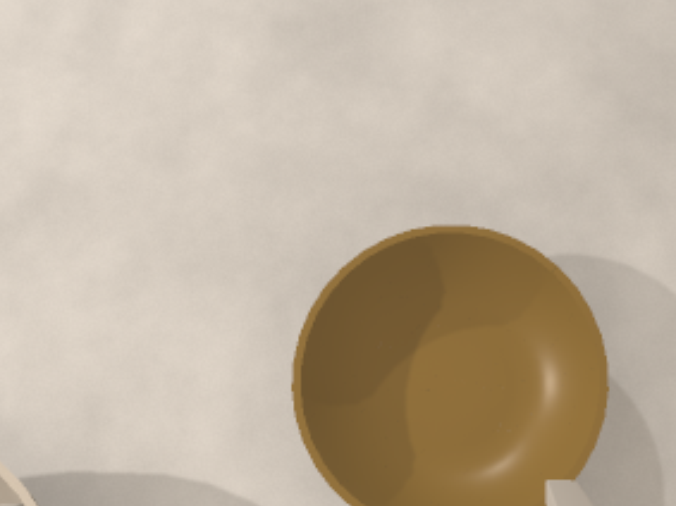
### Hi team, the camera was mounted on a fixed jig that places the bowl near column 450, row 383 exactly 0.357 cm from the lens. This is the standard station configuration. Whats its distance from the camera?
0.357 cm can't be right. It looks like about 0.357 m.

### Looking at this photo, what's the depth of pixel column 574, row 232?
~0.37 m

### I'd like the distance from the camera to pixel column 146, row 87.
~0.413 m

